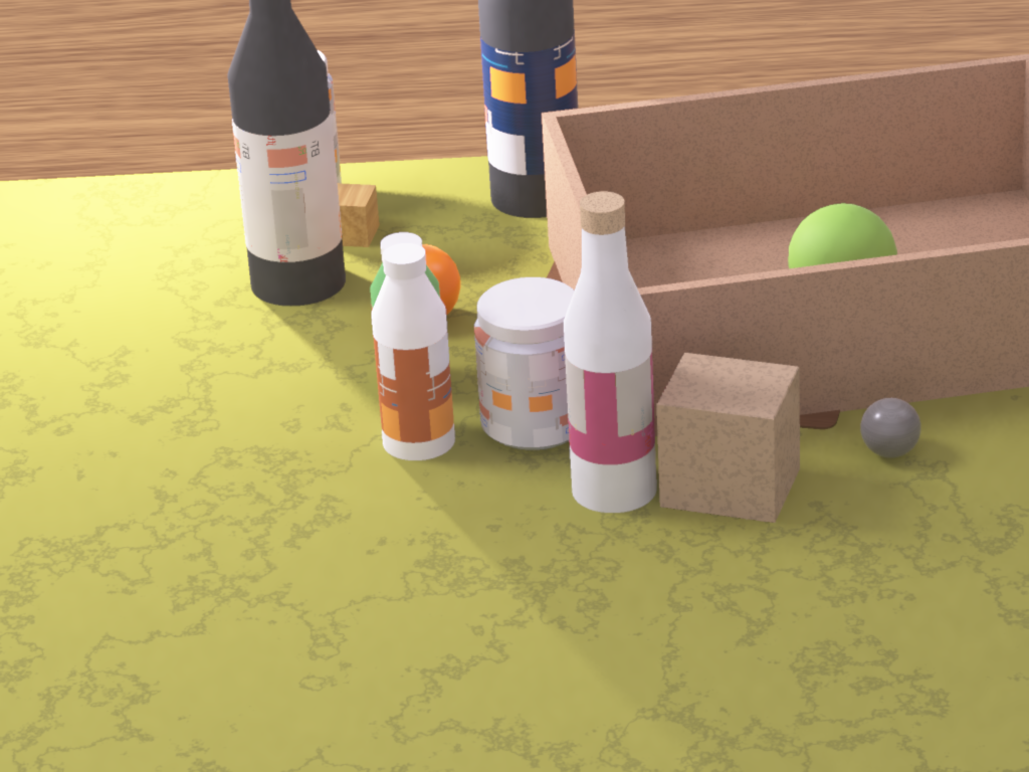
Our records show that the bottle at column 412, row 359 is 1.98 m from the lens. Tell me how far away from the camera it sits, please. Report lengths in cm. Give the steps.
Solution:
Distance = 198.0 cm (given)
No estimate is needed, so the answer is 198.0 cm.
